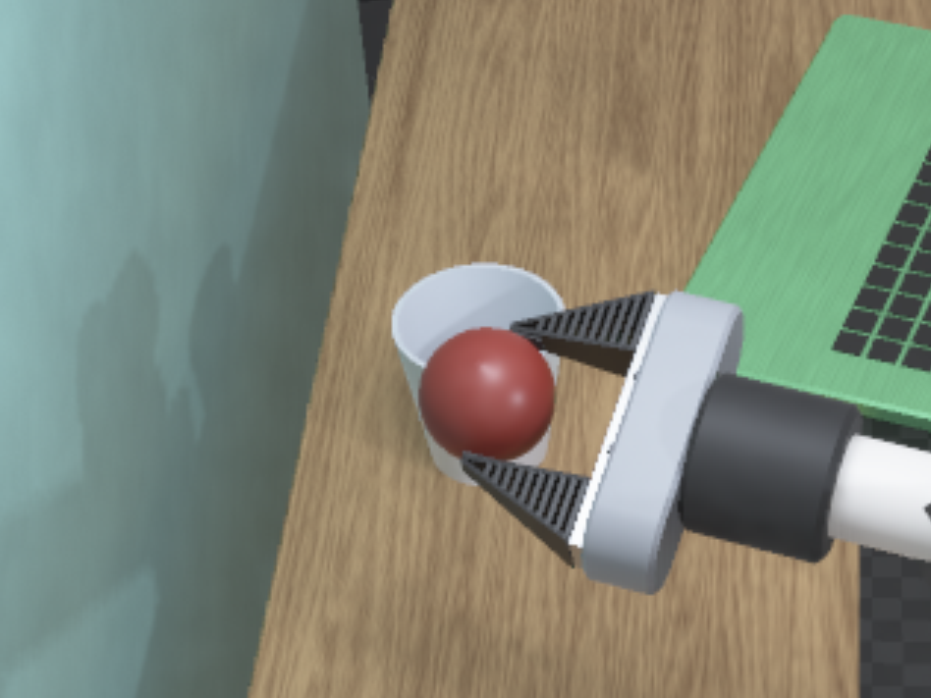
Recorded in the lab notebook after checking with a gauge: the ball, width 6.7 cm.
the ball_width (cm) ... 6.7
